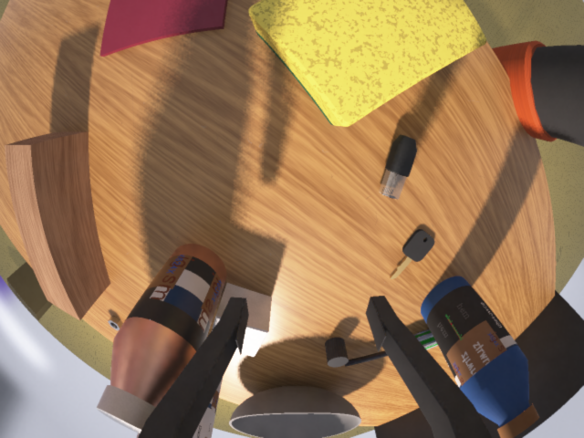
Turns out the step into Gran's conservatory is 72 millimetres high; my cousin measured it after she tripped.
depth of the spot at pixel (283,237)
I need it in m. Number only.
0.149

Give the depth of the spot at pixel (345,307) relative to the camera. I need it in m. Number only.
0.176

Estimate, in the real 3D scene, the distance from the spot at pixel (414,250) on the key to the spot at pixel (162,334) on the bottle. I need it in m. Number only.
0.166

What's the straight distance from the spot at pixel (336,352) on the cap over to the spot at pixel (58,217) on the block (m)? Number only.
0.247

